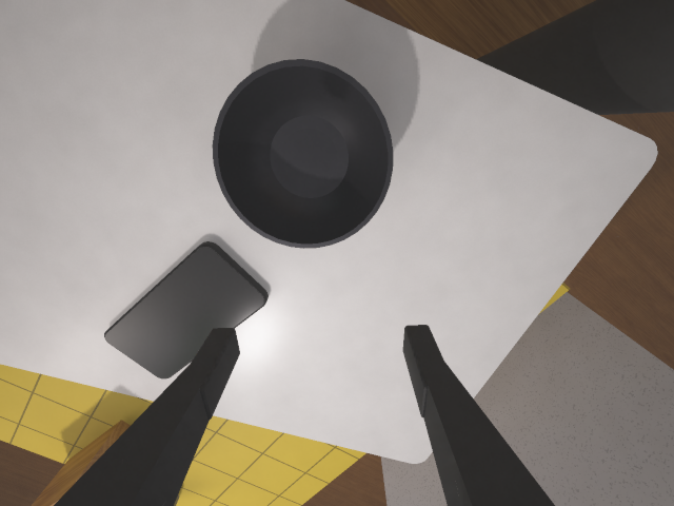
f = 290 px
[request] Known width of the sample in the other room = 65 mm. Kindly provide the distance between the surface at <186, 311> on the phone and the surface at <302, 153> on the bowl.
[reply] 163 mm.
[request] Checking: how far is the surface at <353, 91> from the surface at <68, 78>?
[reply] 182 mm.
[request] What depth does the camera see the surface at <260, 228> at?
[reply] 181 mm.
